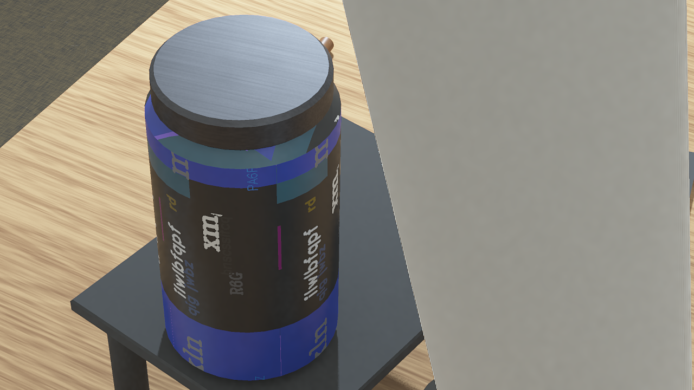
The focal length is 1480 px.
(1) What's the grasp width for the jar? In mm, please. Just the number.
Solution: 77
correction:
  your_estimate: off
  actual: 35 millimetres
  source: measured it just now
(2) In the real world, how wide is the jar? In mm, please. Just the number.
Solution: 35
